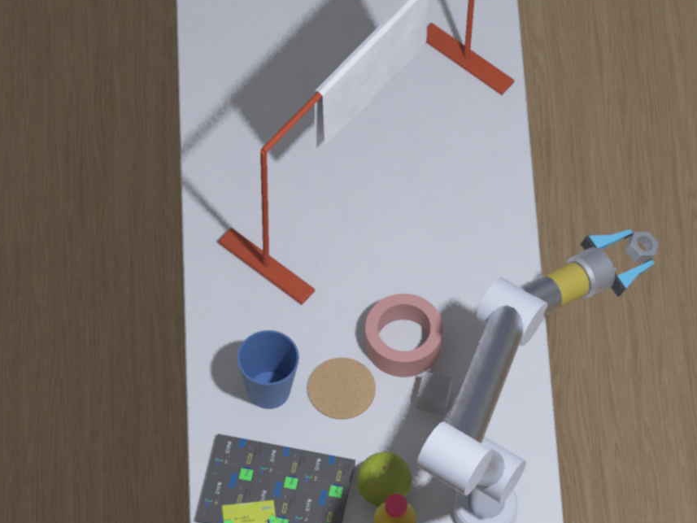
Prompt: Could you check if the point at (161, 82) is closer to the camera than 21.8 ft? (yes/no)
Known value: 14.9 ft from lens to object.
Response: yes

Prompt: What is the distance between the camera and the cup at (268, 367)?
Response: 11.5 ft.

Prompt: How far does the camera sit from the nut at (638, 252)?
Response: 11.2 ft from the camera.

